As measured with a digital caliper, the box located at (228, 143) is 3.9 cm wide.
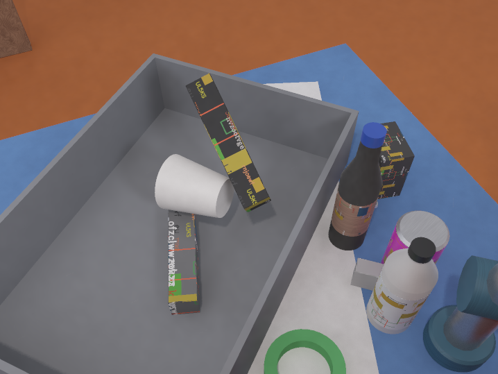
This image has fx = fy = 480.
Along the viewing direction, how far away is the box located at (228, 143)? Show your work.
Actual size = 3.9 cm (your figure)
Edges: (215, 148), (240, 137)
Apparent size = √((240 - 215)² + (148 - 137)²) = 27 px
Distance from the camera = focal length × actual size / apparent size = 480 × 3.9 / 27 = 69.3 cm
